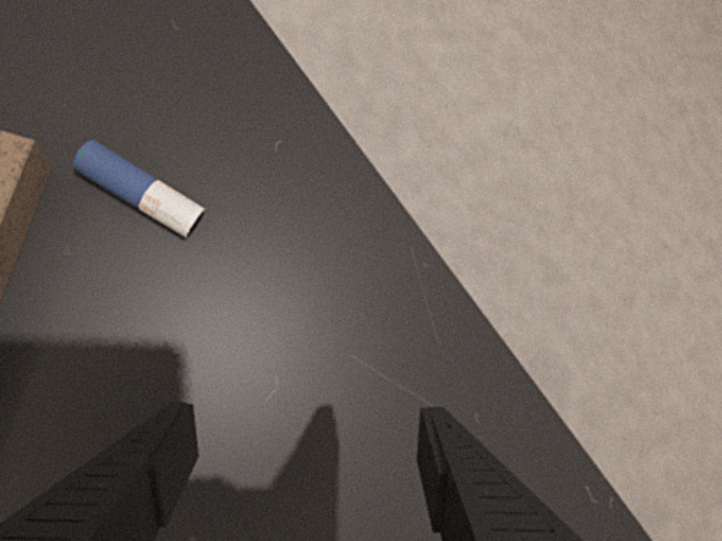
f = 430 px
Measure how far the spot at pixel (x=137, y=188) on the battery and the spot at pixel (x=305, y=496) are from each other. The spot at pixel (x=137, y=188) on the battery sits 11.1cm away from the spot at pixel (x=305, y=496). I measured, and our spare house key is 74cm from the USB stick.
Straight line: 11.1cm.
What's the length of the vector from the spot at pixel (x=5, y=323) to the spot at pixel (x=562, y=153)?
Straight line: 117.1cm.
